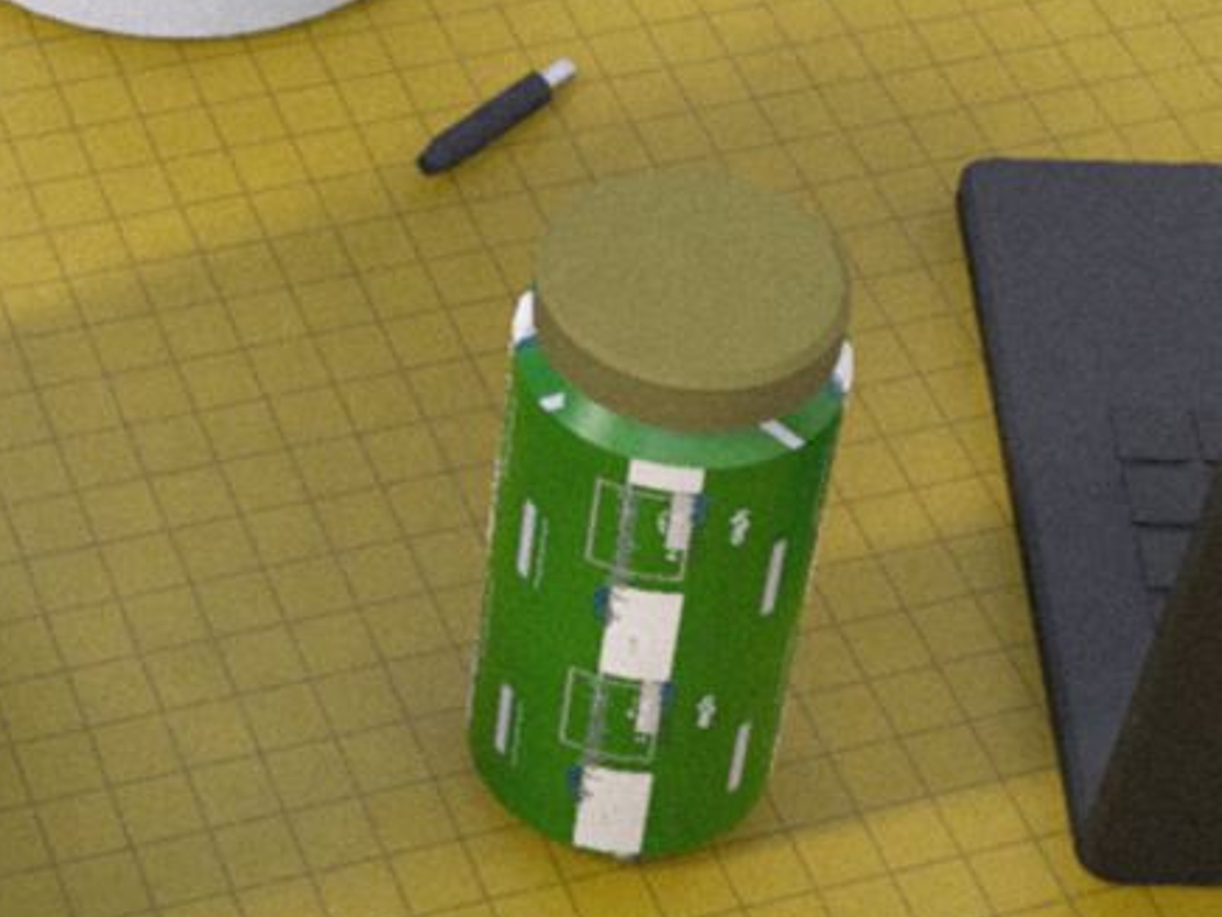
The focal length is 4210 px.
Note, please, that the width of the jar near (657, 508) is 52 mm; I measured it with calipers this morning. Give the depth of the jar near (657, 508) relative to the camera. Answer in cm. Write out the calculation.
True span ≈ 5.2 cm (as stated)
Edge pixels: (493, 492), (816, 533)
Apparent span = √((816 - 493)² + (533 - 492)²) = 326 px
Depth = focal length · true span / apparent span = 4210 · 5.2 / 326 = 67.2 cm
